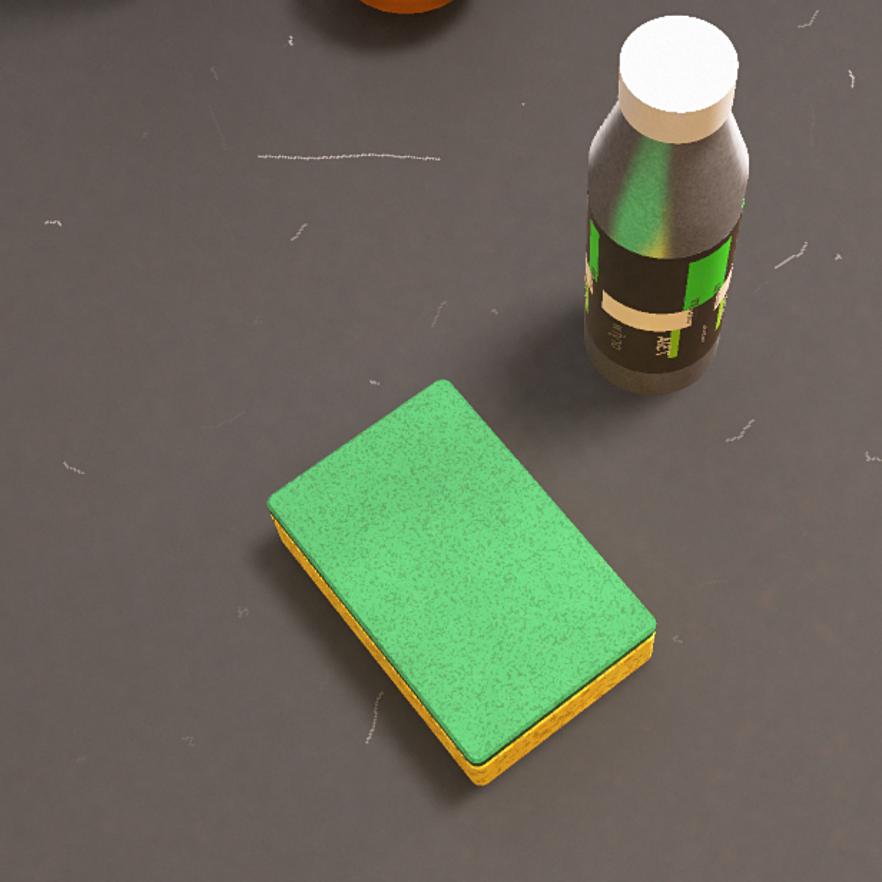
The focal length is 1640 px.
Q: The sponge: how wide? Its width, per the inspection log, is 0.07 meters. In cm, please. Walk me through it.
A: Real span: about 7.0 cm (as stated)
There's nothing to calculate: the width is 7.0 cm.
